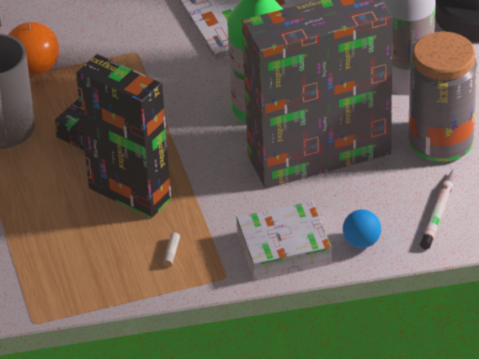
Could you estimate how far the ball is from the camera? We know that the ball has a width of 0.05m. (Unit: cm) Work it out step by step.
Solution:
True span: about 5.0 cm (given)
Edges: (343, 228), (380, 228)
Span in the image = 380 - 343 = 37 px
Focal length: about 2290 px
Distance = focal length * true span / span in the image = 2290 * 5.0 / 37 = 309.5 cm
